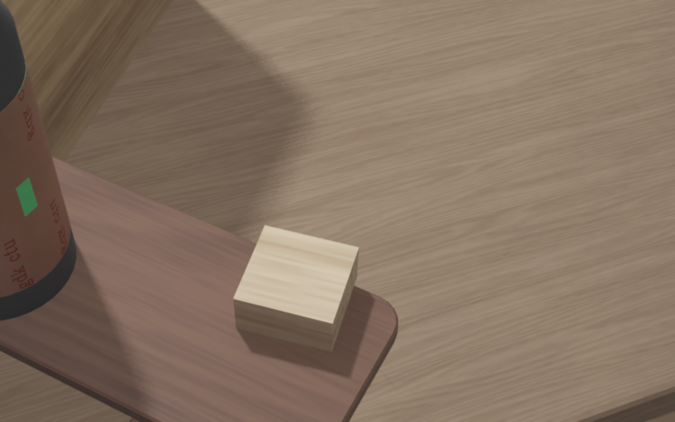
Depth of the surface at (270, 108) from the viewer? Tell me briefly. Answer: Close to 69.1cm.
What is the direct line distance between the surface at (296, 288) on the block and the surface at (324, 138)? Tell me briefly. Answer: Roughly 29.1cm in a straight line.
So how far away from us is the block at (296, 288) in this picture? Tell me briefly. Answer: I'd say 39.2cm.
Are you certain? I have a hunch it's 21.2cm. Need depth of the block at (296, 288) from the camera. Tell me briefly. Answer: Approximately 39.2cm.
